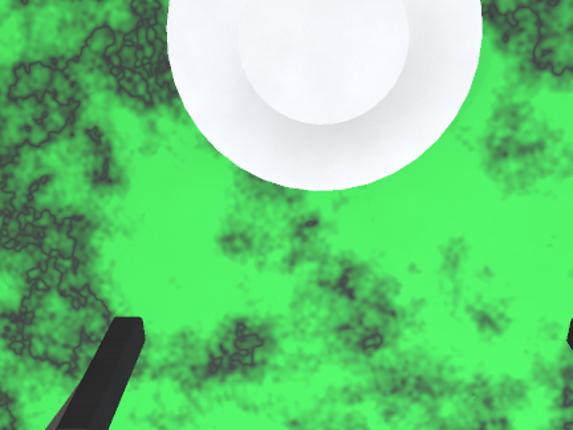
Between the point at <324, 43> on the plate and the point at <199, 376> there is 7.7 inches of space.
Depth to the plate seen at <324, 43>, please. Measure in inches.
Approx. 12.8 inches
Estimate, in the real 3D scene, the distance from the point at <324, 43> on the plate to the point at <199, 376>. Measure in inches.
7.7 inches
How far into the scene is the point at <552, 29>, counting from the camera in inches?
Approx. 12.4 inches
